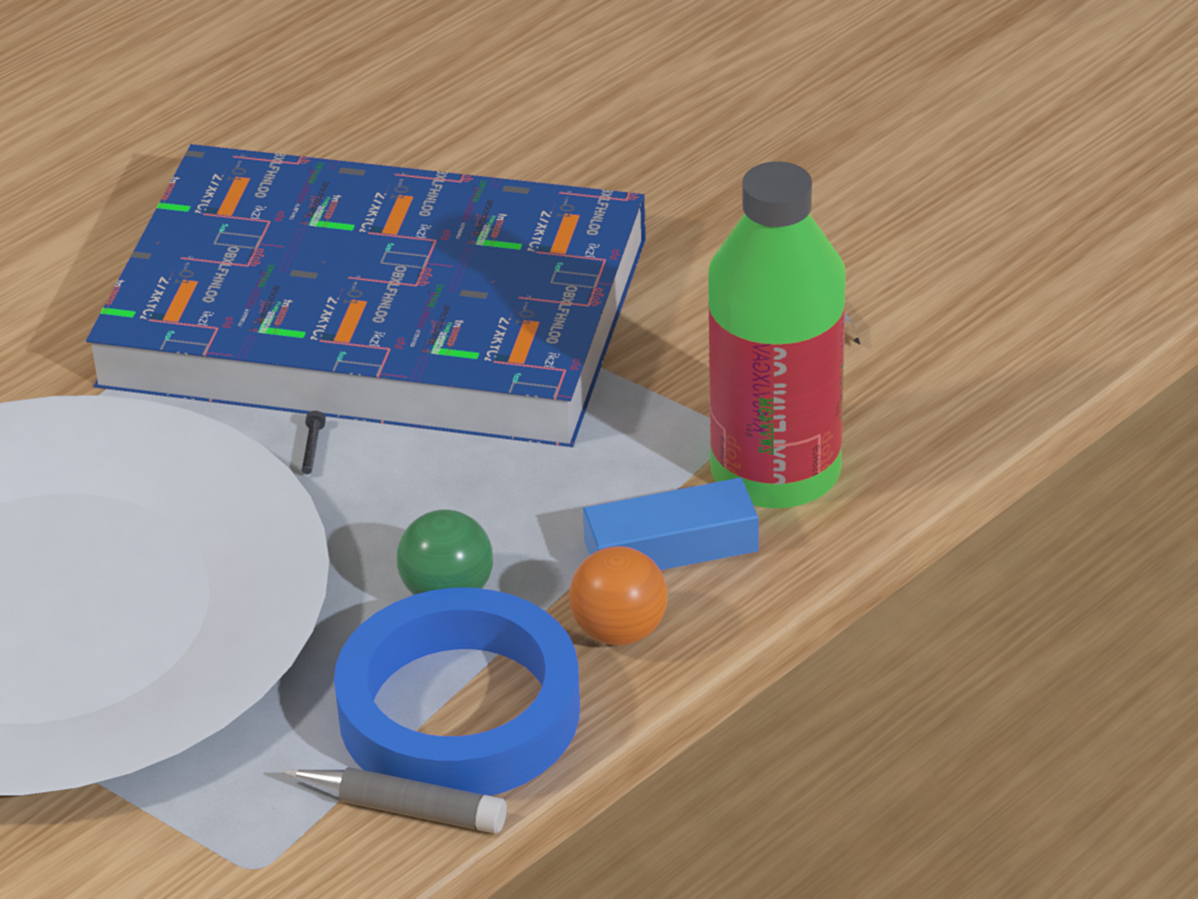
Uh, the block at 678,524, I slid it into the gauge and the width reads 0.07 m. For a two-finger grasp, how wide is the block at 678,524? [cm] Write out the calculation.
Real size ≈ 7.0 cm (as stated)
No estimate is needed, so the answer is 7.0 cm.
